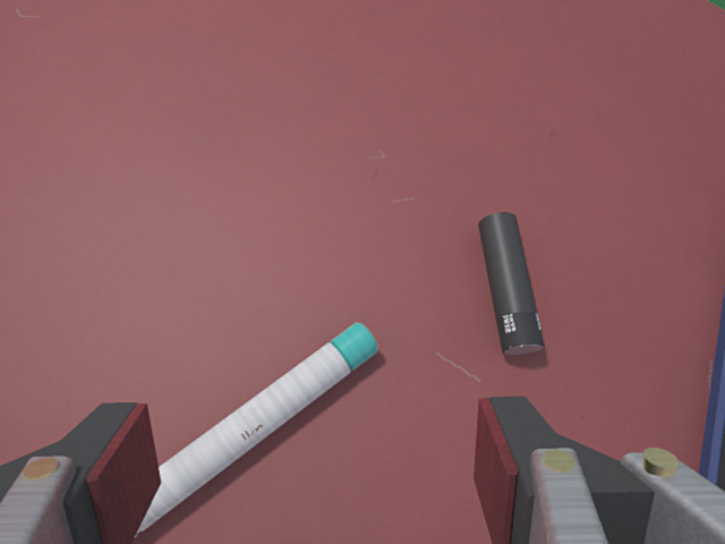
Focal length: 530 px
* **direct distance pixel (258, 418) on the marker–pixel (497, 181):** 130 mm
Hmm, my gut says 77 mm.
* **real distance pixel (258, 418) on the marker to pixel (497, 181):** 130 mm
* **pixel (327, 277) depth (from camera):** 194 mm
